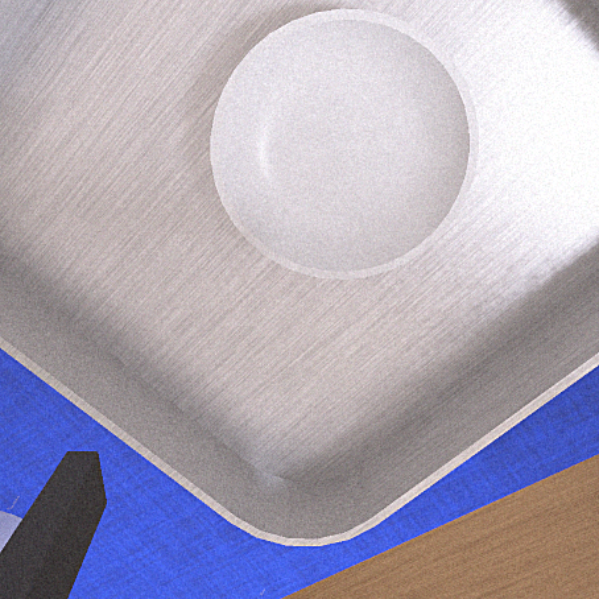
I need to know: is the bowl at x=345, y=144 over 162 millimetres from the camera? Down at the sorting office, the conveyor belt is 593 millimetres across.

yes

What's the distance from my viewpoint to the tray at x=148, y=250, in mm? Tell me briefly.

Estimated at 223 millimetres.

